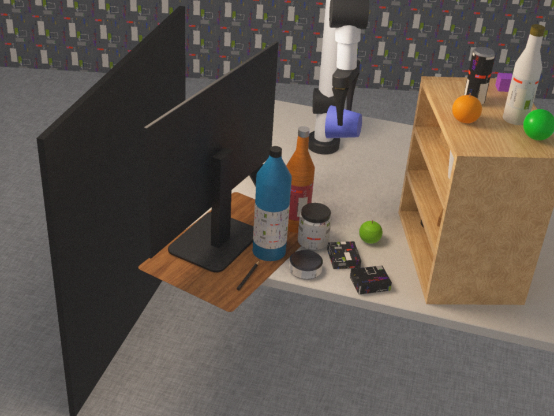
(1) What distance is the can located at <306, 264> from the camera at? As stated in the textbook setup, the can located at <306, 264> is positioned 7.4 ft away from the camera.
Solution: 7.4 ft
